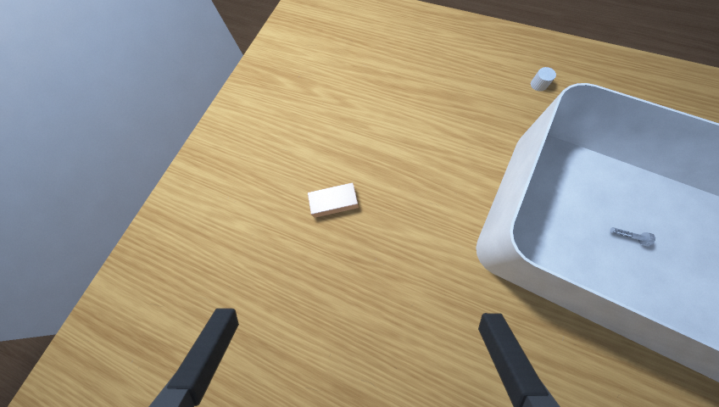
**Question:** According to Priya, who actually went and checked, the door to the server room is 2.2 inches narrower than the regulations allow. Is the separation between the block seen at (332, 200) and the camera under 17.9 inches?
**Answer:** yes

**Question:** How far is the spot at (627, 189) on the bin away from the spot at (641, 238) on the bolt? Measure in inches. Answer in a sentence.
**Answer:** Going straight from the spot at (627, 189) on the bin to the spot at (641, 238) on the bolt covers 2.4 inches.

